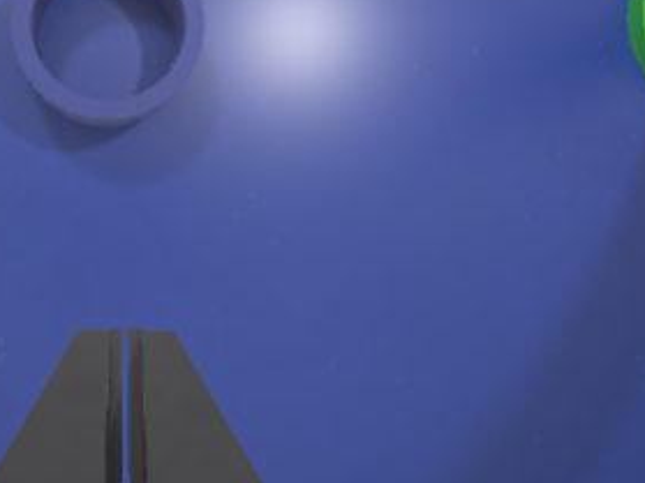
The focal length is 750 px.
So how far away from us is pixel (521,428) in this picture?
481 mm
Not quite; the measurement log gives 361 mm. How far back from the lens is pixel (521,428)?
361 mm
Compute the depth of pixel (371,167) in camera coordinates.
325 mm
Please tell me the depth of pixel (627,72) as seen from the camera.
364 mm
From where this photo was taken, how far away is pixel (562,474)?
372 mm
